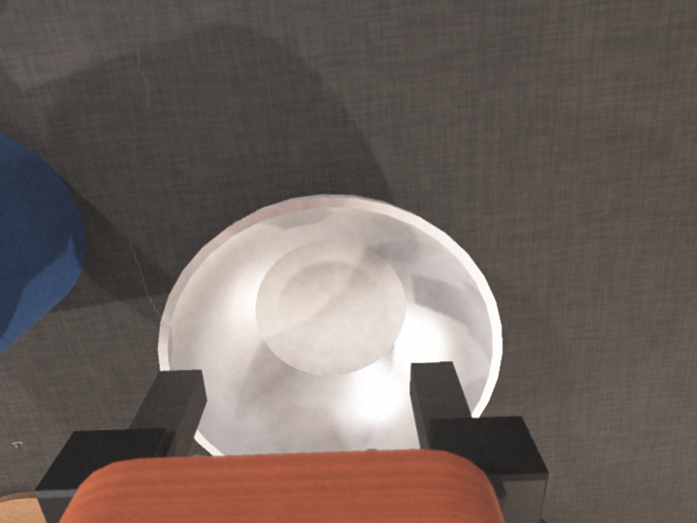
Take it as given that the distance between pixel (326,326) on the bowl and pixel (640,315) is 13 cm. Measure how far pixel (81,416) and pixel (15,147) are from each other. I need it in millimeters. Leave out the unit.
114

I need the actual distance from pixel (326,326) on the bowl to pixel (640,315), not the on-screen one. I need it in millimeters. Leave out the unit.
130

